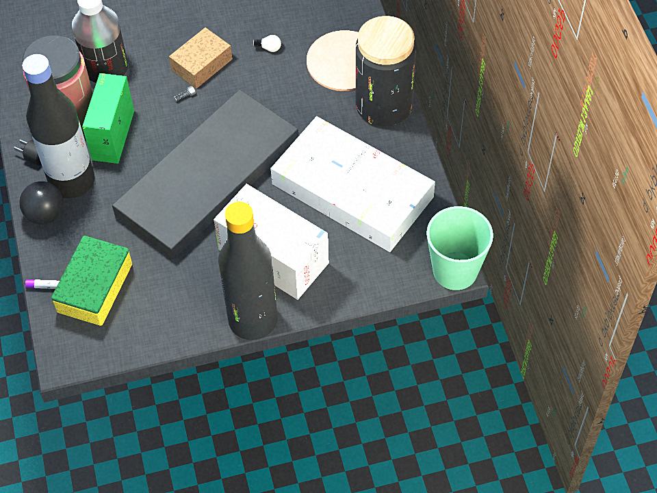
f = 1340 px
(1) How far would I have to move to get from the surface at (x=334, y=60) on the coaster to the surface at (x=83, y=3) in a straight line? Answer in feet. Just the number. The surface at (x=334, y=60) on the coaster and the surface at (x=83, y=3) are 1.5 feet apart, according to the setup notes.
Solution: 1.5
